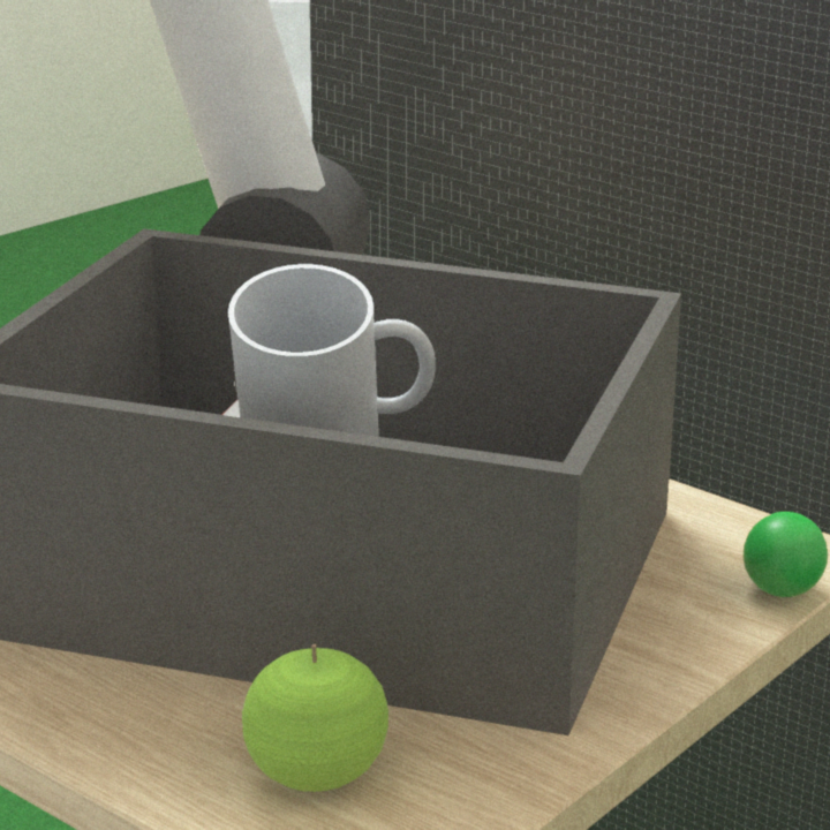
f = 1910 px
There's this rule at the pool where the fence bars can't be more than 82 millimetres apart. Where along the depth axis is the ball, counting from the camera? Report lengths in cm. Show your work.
Actual span ≈ 5.5 cm
Endpoints: (748, 573), (822, 536)
Apparent span = √((822 − 748)² + (573 − 536)²) = 83 px
Distance = focal length × actual span / apparent span = 1910 × 5.5 / 83 = 126.6 cm
